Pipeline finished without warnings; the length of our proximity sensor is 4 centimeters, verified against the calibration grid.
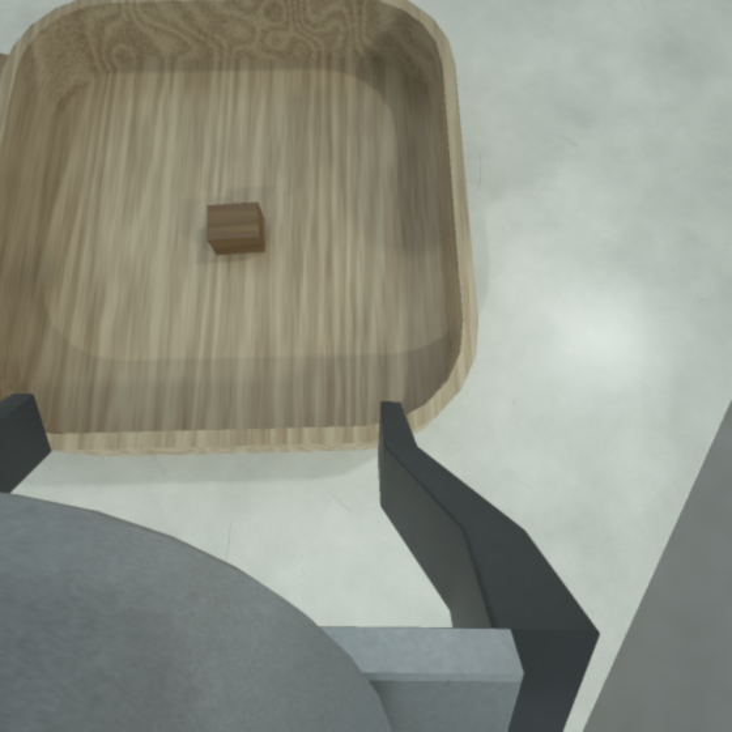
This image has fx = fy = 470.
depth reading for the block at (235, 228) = 24 centimeters.
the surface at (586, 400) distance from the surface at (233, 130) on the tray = 25 centimeters.
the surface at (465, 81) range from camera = 29 centimeters.
